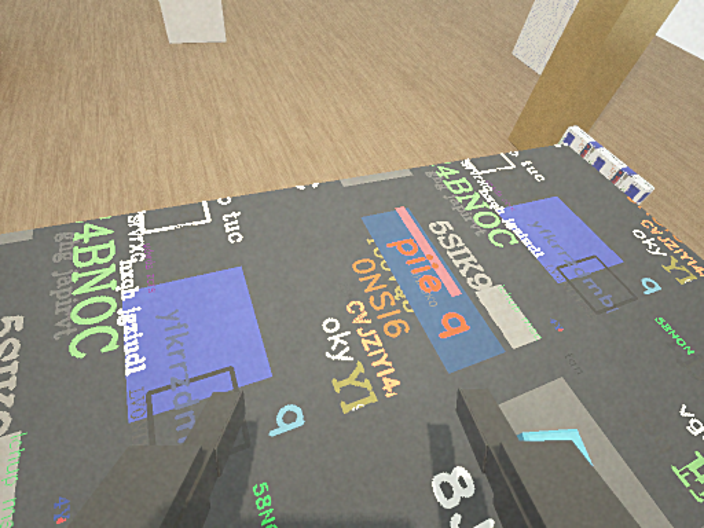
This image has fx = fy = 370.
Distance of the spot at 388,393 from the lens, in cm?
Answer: 18.6 centimeters.
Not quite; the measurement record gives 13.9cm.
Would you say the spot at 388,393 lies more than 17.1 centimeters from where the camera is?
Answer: No.
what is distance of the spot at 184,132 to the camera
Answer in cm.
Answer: 131.7 centimeters.
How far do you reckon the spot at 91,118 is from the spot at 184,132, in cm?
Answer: 32.1 centimeters.
